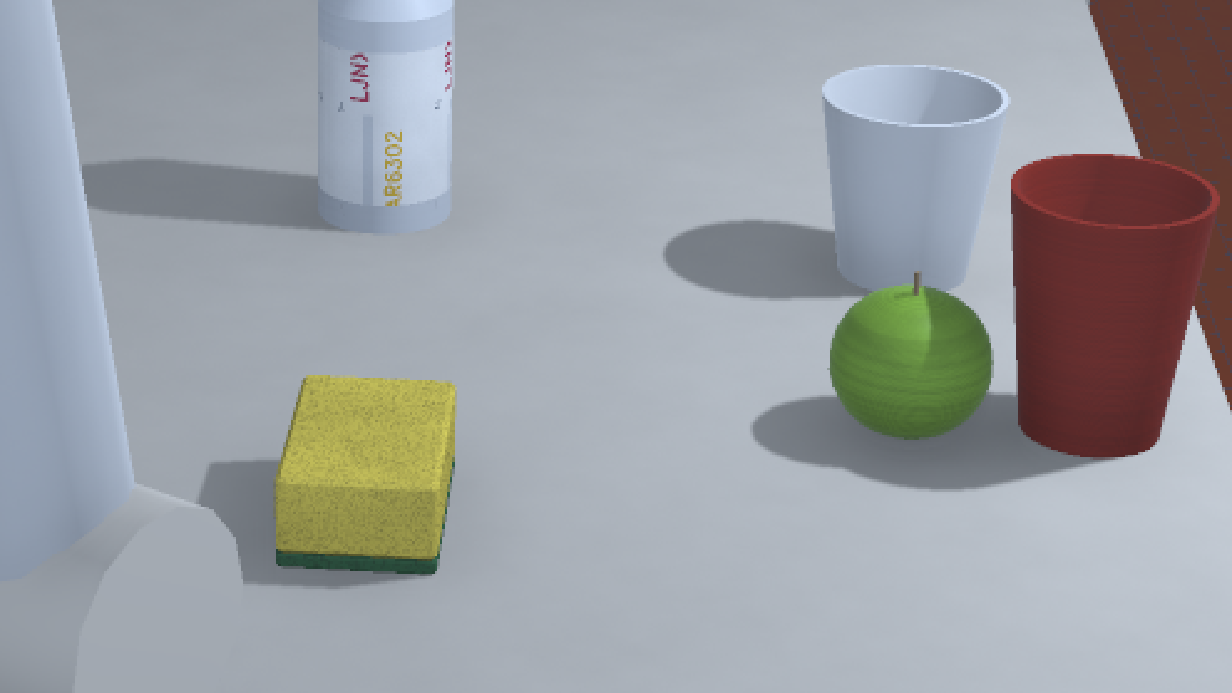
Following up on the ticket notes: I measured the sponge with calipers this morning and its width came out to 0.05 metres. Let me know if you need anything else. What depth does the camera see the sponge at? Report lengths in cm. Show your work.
Real size ≈ 5.0 cm (as stated)
Edge pixels: (279, 470), (450, 478)
Size in the image = sqrt((450 - 279)^2 + (478 - 470)^2) = 171 px
Focal length ≈ 3140 px
Distance from the camera = focal length * real size / size in the image = 3140 * 5.0 / 171 = 91.8 cm
